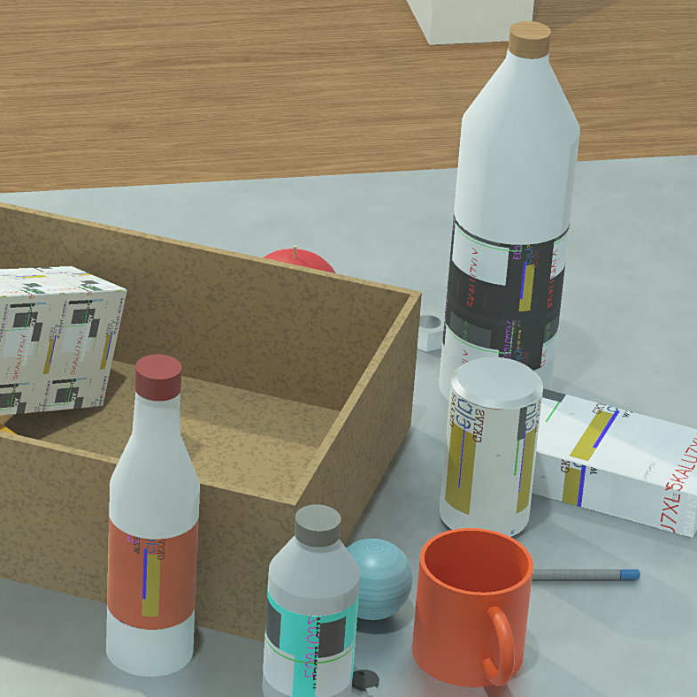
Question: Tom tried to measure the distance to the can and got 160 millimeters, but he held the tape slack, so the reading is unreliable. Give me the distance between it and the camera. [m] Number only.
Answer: 2.26

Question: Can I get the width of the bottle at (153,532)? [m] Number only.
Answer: 0.06

